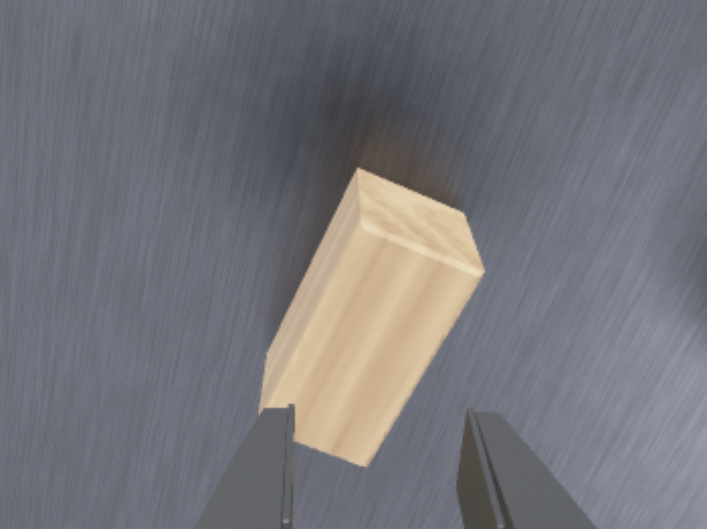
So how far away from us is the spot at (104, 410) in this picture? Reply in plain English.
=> Somewhere near 6.6 inches.
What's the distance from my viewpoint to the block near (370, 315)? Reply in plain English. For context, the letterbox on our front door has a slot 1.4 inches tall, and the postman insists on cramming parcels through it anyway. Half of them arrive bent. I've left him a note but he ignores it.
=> It's roughly 5.1 inches from the lens.
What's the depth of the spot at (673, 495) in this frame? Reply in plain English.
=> 7.1 inches, roughly.
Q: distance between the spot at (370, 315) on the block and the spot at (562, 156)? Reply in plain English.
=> My estimate is 1.8 inches.
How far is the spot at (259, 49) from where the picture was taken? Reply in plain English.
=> Depth: 5.4 inches.
